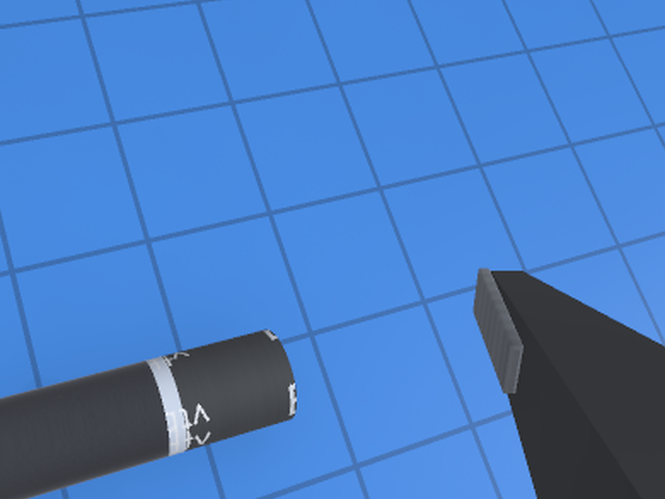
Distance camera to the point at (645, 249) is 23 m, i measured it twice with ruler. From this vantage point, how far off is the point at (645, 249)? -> I think there's been a mix-up: it looks like 0.252 m, not 23 m.
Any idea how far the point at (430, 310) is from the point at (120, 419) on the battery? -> 0.09 m.
